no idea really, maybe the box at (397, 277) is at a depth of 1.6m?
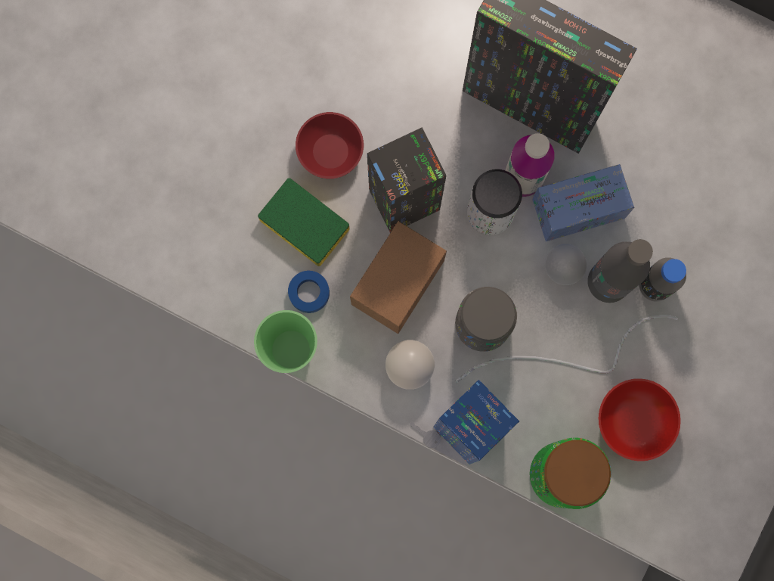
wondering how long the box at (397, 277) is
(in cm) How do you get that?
Depth ~ 176.1 cm
Opposite edges: (372, 317), (423, 237)
Size in the image = sqrt((423 - 372)**2 + (317 - 237)**2) = 95 px
Focal length ~ 1320 px
True size = depth * size in the image / focal length = 176.1 * 95 / 1320 = 12.7 cm
